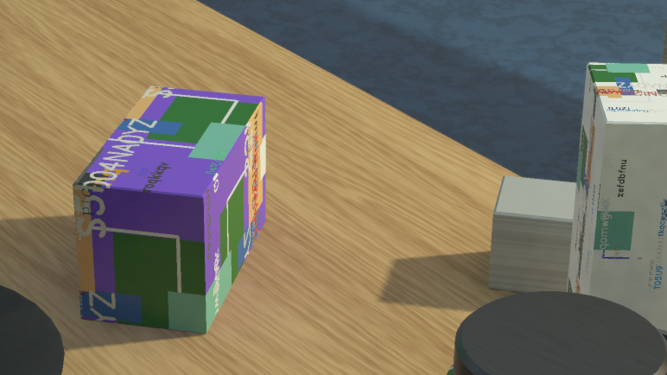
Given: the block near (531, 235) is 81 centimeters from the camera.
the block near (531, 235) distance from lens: 81 centimeters
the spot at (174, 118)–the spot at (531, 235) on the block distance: 18 centimeters
